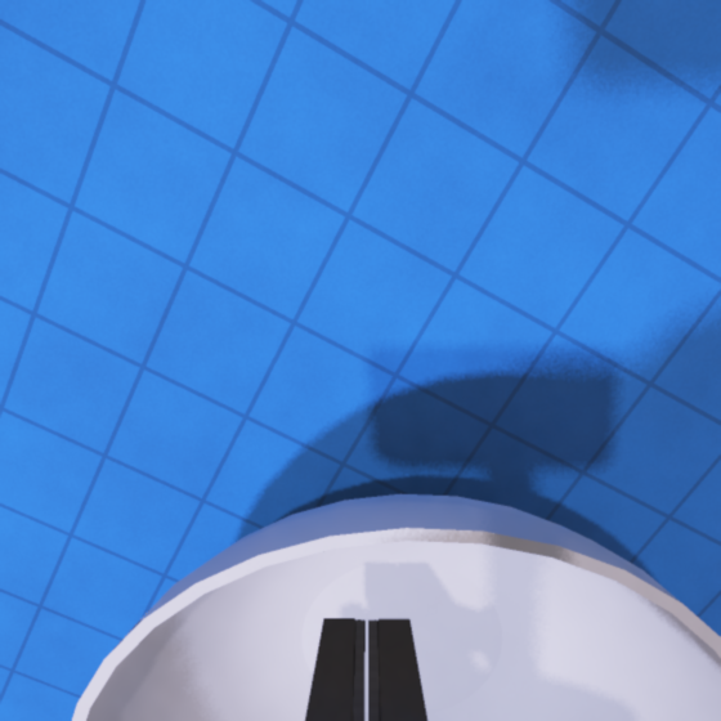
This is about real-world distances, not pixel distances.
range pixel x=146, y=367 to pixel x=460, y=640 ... 0.14 m.
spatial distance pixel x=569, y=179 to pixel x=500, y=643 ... 0.15 m.
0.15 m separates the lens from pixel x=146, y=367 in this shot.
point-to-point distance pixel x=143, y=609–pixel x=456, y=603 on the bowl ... 0.11 m.
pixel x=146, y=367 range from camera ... 0.15 m.
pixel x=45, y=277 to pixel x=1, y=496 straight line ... 0.07 m.
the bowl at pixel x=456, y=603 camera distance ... 0.17 m.
